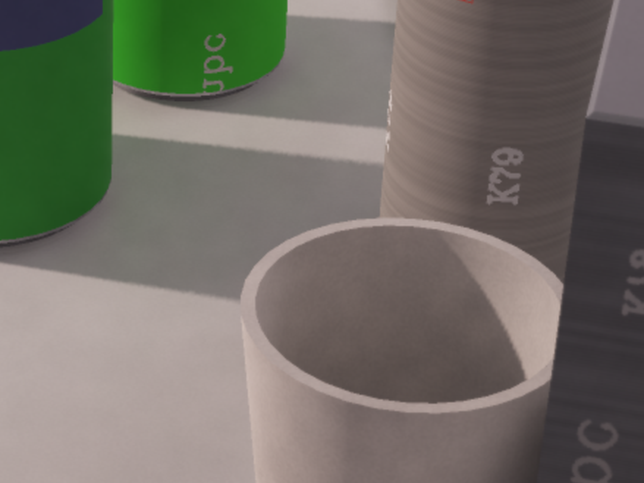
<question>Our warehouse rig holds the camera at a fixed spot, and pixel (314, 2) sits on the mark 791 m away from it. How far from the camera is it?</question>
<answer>About 791 mm, going by the photo. Is 791 m a typo?</answer>
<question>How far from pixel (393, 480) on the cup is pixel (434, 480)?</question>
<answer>8 mm</answer>
